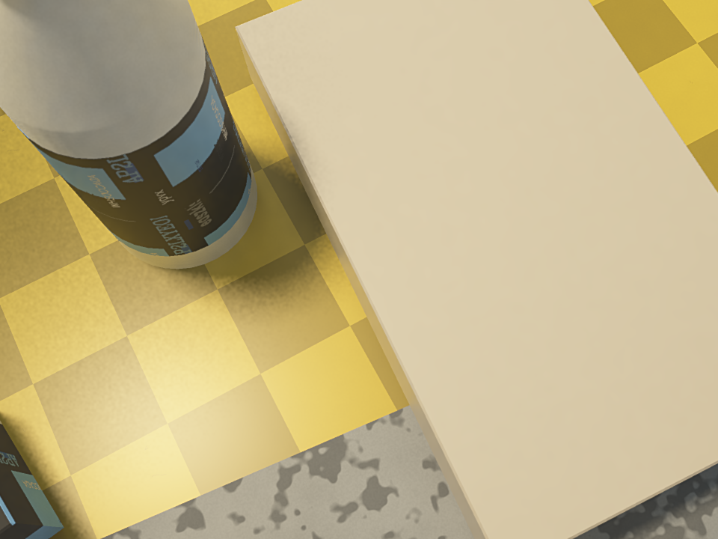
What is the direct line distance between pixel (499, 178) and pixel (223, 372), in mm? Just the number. 129
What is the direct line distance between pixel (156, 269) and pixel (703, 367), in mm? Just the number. 211
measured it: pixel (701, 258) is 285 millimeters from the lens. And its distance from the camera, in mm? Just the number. 285
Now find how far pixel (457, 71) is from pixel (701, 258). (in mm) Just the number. 114
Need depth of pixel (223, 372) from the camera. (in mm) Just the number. 320
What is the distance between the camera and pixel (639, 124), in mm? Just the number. 304
